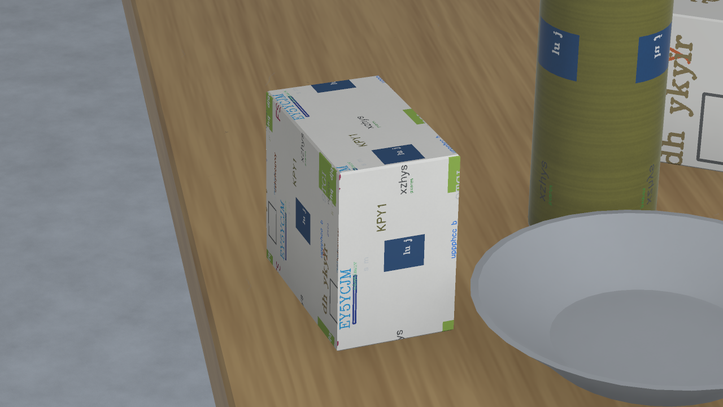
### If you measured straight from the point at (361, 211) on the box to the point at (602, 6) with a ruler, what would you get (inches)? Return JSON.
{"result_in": 5.1}

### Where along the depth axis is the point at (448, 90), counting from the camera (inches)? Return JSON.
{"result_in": 41.7}

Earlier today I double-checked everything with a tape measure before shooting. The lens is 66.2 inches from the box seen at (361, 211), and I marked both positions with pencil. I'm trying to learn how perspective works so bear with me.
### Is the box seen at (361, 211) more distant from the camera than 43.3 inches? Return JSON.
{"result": true}

